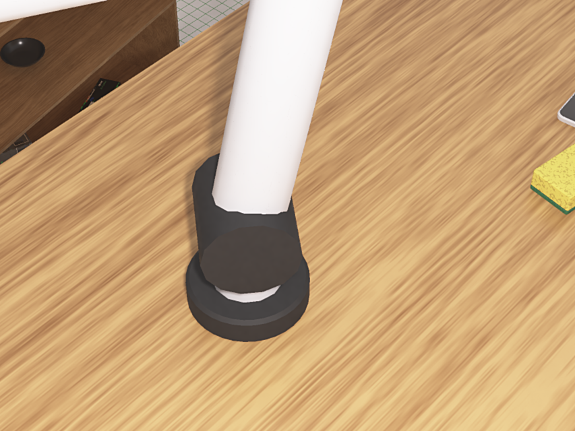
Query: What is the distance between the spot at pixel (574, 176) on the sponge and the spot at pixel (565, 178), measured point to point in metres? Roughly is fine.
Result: 0.01
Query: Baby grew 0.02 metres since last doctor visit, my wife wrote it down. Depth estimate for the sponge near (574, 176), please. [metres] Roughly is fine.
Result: 1.35
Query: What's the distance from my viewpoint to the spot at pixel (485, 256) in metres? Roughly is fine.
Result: 1.31
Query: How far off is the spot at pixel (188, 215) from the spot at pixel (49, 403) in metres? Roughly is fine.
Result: 0.28
